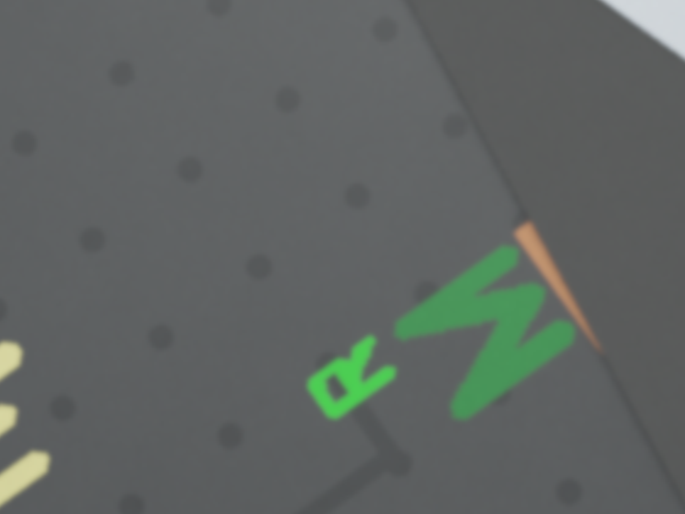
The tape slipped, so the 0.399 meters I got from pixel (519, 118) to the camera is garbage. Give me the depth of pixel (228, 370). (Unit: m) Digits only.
0.117
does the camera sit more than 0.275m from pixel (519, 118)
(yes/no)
No.
